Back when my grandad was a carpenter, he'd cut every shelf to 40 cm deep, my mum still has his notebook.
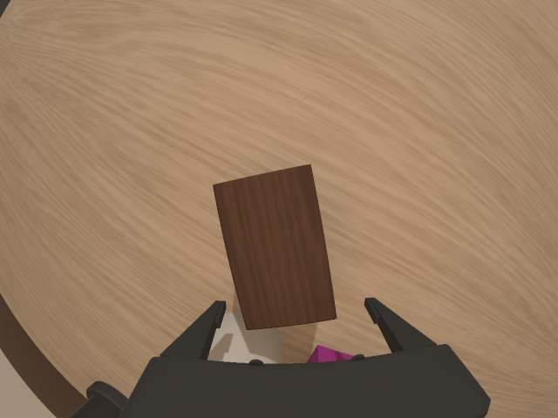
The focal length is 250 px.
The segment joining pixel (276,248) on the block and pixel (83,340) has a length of 30.3 cm.
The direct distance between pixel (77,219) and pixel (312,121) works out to 24.5 cm.
